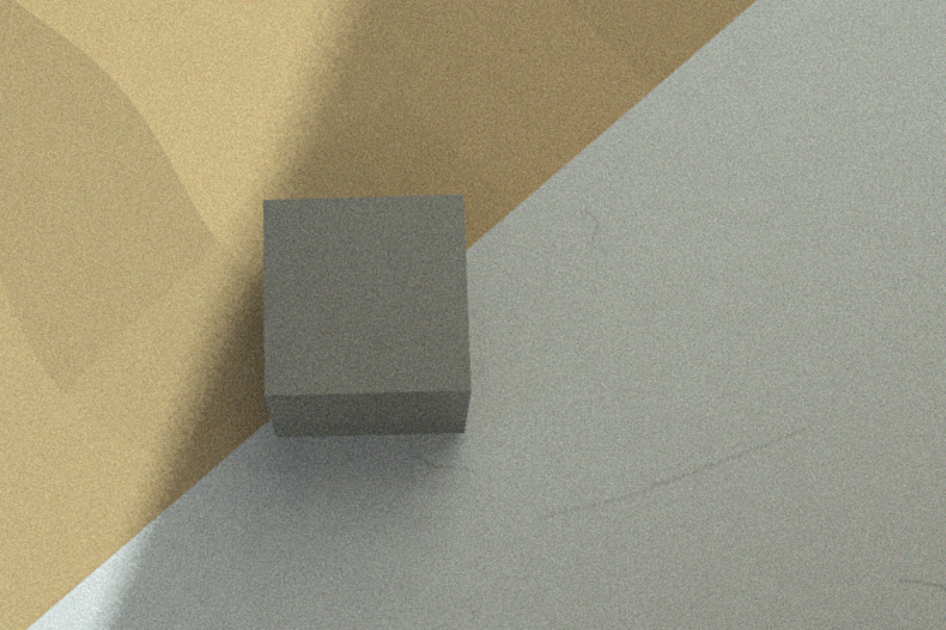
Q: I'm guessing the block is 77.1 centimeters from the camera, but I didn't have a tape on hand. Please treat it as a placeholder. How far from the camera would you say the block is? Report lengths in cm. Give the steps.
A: Physical size ≈ 4.0 cm
Opposite edges: (264, 318), (467, 313)
Size in the image = √((467 − 264)² + (318 − 313)²) = 203 px
Focal length ≈ 2090 px
Distance = focal length × physical size / size in the image = 2090 × 4.0 / 203 = 41.2 cm
